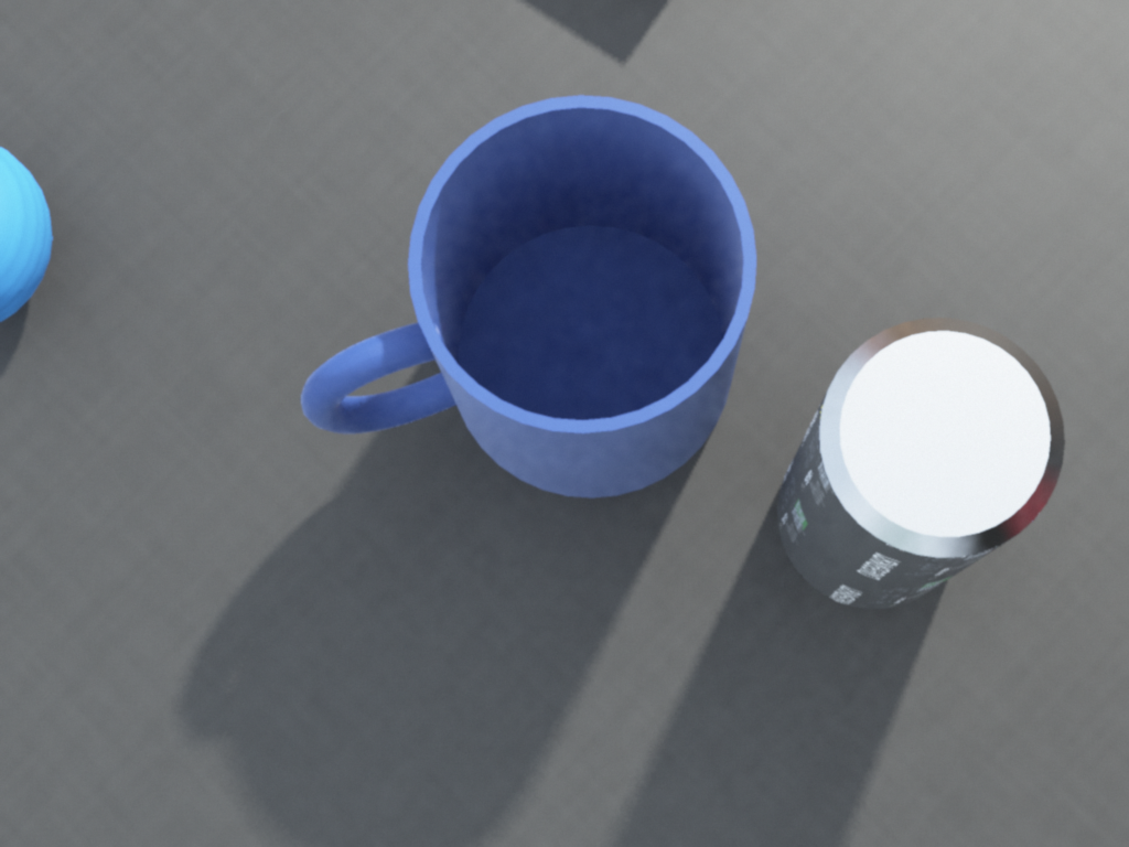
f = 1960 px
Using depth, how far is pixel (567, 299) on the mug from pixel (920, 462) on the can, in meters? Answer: 0.168 meters
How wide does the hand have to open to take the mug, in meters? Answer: 0.081 meters
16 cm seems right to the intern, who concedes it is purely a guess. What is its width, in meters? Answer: 0.081 meters
